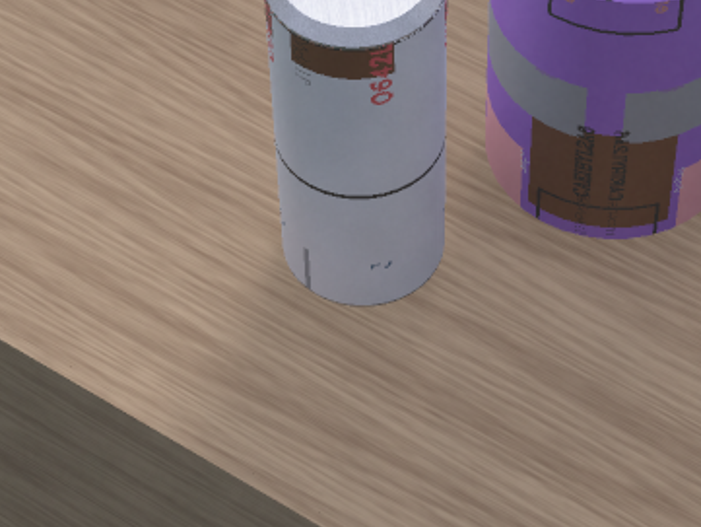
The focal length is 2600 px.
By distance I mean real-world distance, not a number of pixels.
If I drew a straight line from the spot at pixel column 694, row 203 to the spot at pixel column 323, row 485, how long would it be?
15.5cm.
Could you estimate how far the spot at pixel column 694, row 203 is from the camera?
84.5cm.
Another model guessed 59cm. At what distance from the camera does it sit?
84.5cm.
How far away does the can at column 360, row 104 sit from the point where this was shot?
75.4cm.
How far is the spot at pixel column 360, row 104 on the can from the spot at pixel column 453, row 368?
11.1cm.
